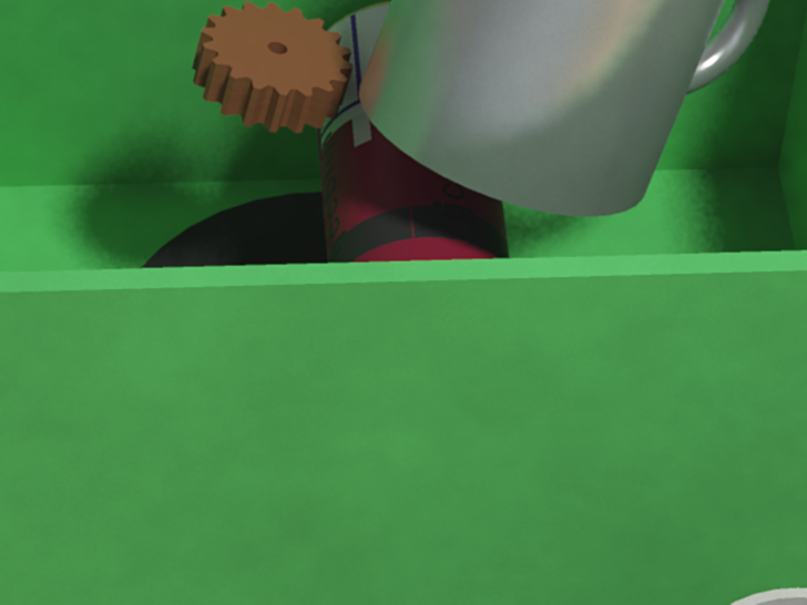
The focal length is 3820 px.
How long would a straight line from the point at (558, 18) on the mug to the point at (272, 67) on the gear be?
4.3 inches
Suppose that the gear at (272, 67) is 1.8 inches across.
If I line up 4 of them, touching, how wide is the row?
7.2 inches
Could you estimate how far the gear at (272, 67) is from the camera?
44.5 inches
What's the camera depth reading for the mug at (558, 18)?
41.5 inches
